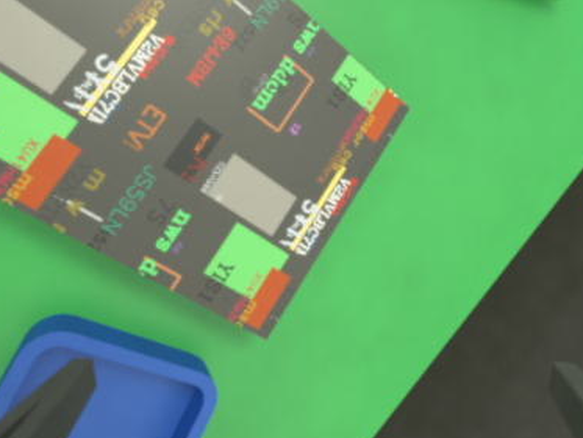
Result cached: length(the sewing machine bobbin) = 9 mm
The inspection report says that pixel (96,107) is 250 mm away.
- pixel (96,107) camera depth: 250 mm.
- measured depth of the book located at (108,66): 248 mm.
